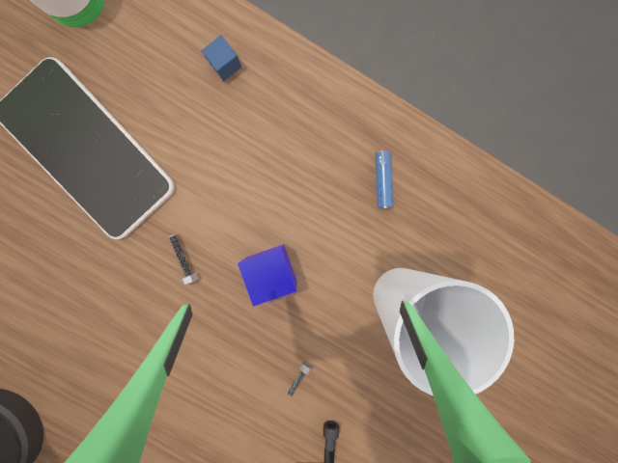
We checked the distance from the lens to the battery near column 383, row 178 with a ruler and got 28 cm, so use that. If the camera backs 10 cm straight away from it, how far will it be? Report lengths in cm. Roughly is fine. It works out to 38 cm.
